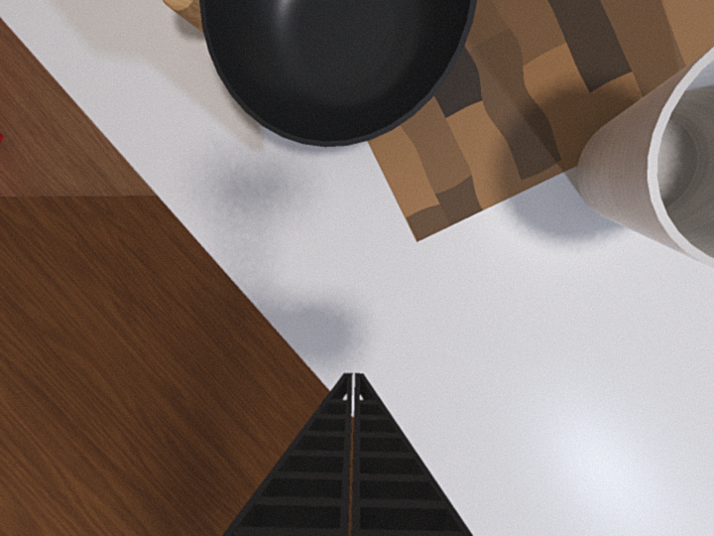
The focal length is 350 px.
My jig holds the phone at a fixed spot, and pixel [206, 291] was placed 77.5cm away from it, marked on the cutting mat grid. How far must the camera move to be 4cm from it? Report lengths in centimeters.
73.5cm
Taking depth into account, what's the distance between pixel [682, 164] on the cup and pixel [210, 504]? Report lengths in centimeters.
61.9cm
